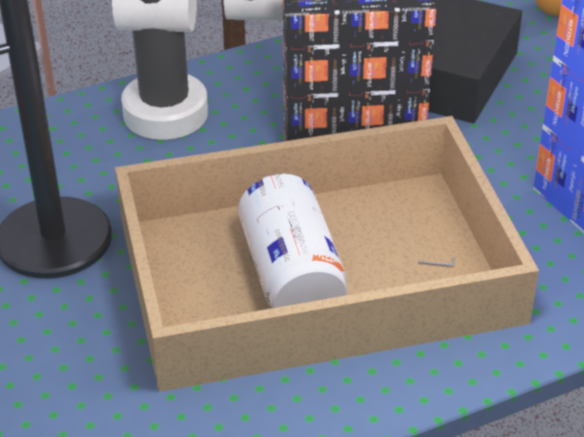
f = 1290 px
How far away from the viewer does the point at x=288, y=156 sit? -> 1.42m
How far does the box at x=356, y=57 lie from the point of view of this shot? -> 1.4m
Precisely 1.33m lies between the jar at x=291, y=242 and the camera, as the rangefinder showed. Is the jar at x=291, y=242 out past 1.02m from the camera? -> yes
